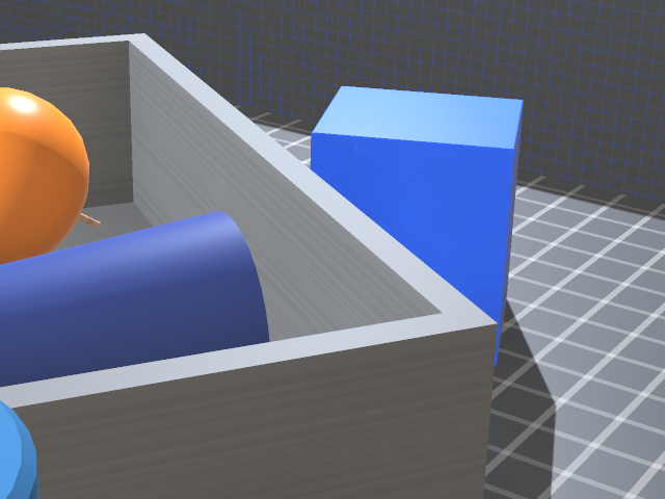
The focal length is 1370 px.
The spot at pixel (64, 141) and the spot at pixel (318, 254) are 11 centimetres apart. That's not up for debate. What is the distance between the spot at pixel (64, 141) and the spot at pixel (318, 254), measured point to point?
11 centimetres
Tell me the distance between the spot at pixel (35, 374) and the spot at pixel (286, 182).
~10.3 centimetres
